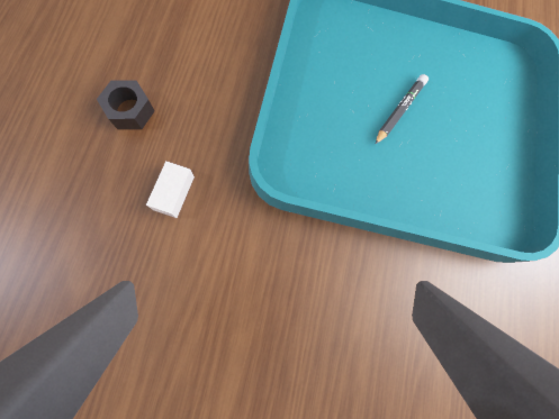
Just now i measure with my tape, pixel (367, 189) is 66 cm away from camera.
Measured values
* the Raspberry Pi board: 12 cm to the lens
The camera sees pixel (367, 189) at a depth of 66 cm.
